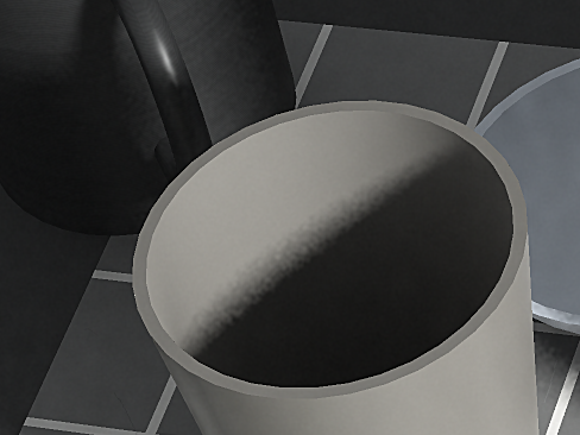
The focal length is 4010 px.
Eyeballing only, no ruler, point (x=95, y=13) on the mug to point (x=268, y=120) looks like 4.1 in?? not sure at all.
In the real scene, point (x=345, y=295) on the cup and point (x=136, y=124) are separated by 4.2 in, point to point.
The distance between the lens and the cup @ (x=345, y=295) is 35.7 in.
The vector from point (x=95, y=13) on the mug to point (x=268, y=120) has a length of 4 in.
